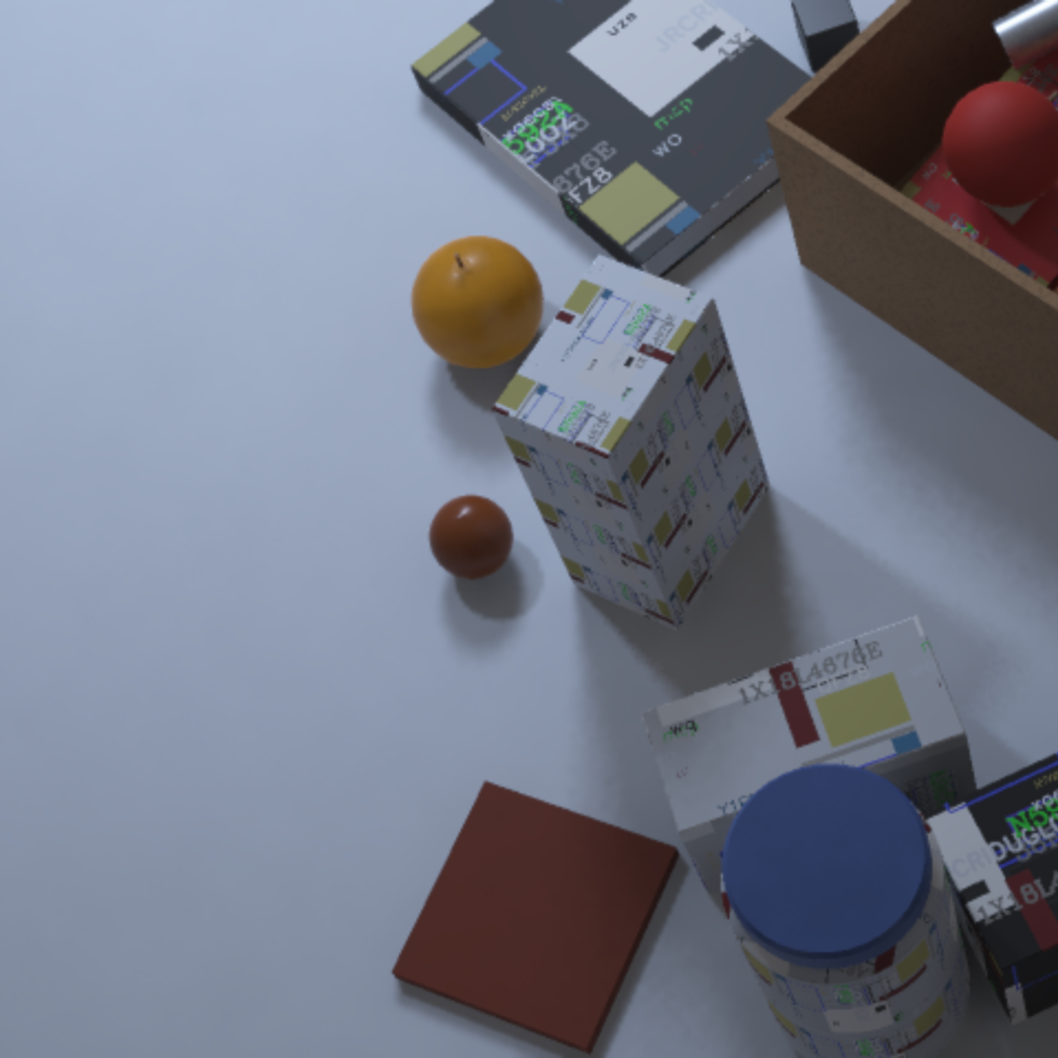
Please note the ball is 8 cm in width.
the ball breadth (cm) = 8
